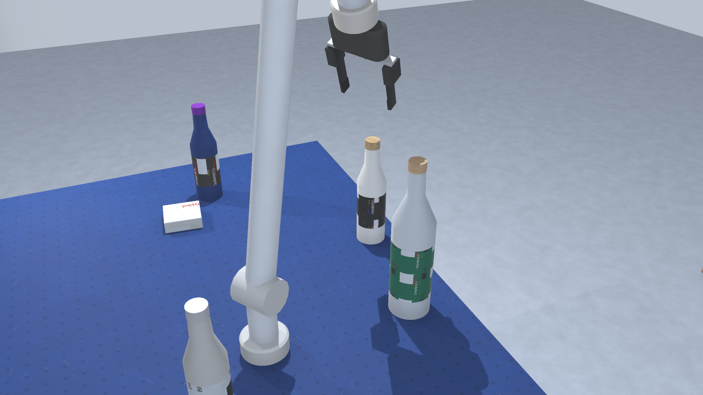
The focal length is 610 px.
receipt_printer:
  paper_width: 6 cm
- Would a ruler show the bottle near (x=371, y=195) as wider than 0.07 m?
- no
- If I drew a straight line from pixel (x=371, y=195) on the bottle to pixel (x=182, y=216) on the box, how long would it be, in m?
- 0.42 m
